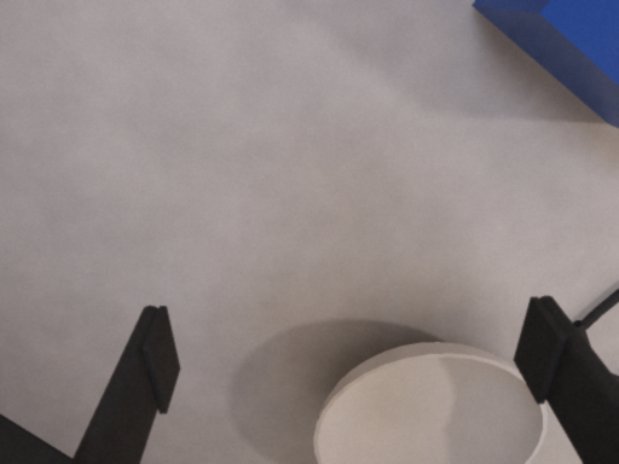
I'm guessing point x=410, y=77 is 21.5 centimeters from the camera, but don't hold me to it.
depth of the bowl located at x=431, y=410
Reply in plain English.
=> The bowl located at x=431, y=410 has a depth from the camera of 35.8 centimeters.
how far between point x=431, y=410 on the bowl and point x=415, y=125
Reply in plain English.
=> Point x=431, y=410 on the bowl and point x=415, y=125 are 22.8 centimeters apart.
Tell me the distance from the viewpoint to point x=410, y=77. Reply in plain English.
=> Along the camera's viewing axis, point x=410, y=77 is 24.3 centimeters out.
